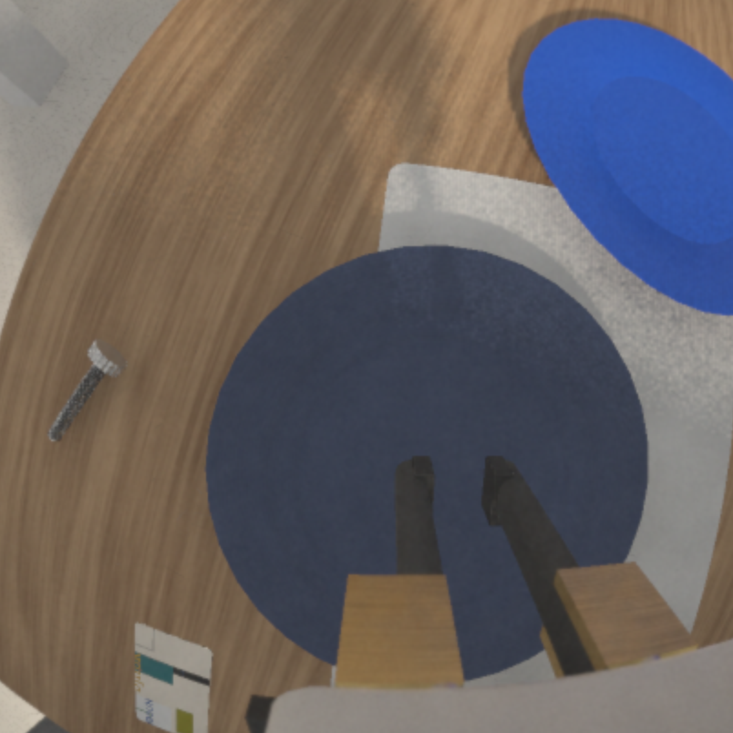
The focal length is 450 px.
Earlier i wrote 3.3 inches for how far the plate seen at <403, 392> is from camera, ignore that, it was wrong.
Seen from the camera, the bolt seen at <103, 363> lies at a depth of 8.4 inches.
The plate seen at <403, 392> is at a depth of 8.8 inches.
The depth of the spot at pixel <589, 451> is 8.2 inches.
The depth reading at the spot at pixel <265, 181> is 9.5 inches.
